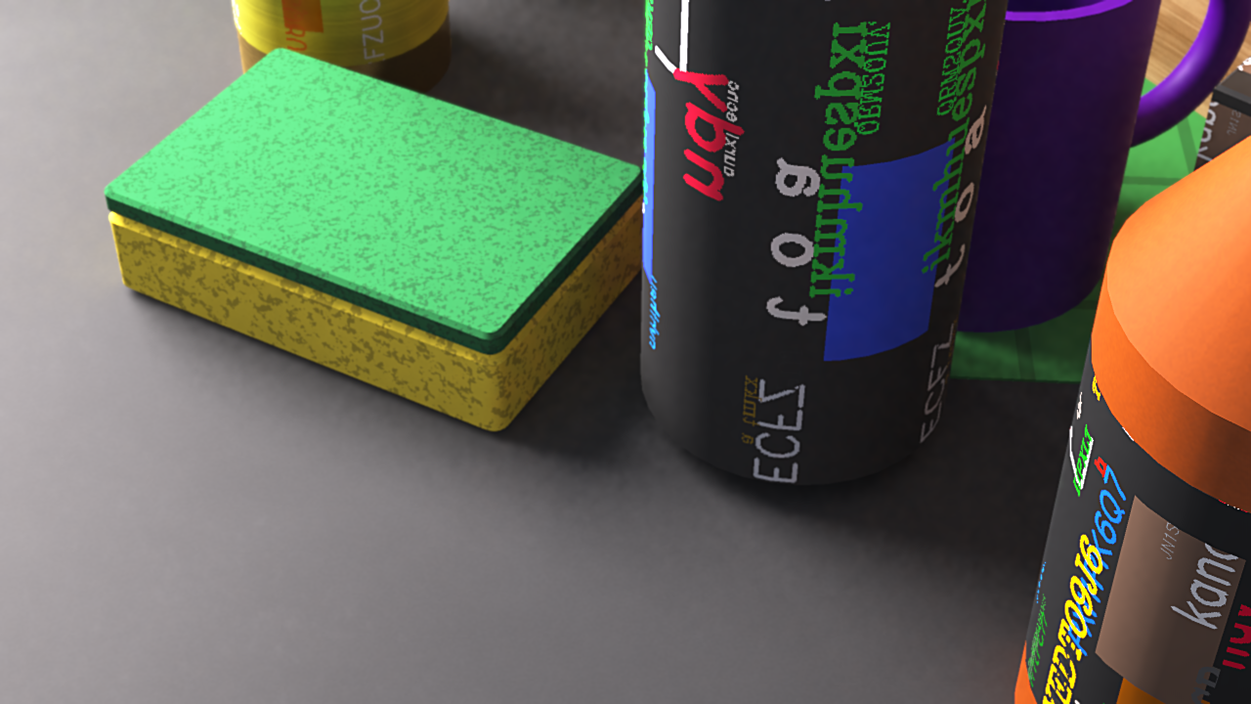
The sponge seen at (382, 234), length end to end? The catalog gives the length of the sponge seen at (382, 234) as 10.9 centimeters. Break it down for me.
Actual size = 10.9 cm, as given
There's nothing to calculate: the length is 10.9 cm.
